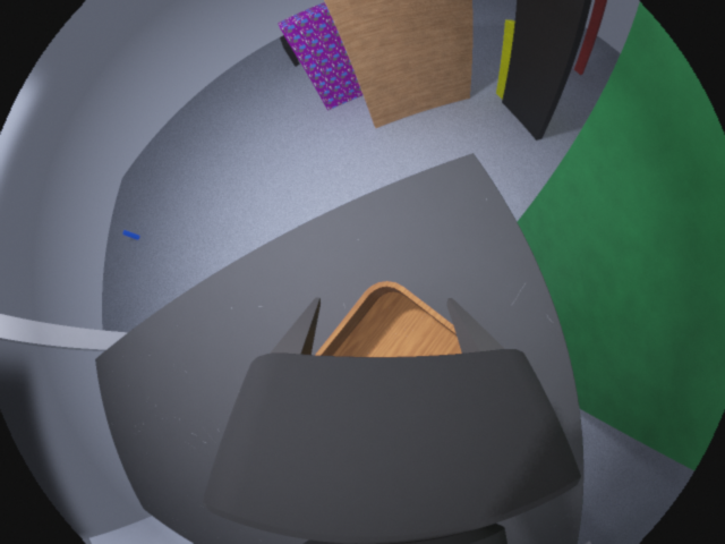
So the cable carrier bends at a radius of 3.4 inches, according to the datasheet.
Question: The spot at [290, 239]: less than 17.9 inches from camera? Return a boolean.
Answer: true

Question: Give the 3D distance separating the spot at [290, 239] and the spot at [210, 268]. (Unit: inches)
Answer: 61.6 inches

